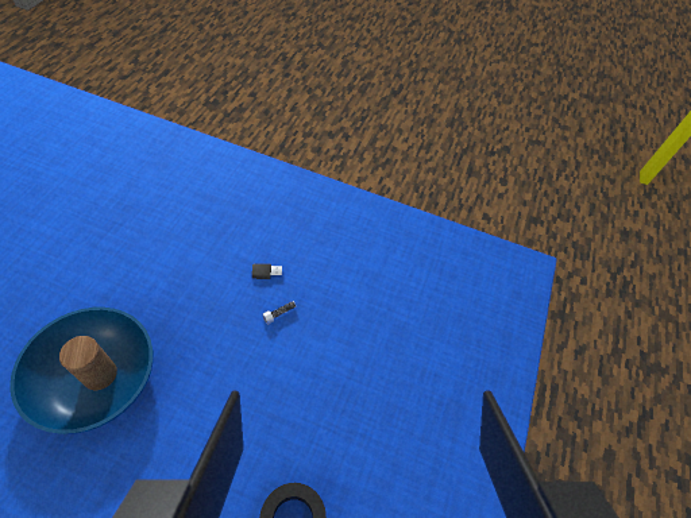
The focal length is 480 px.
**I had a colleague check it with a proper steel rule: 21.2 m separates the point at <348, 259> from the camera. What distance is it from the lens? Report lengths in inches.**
About 21.2 inches, going by the photo. Is 21.2 m a typo?

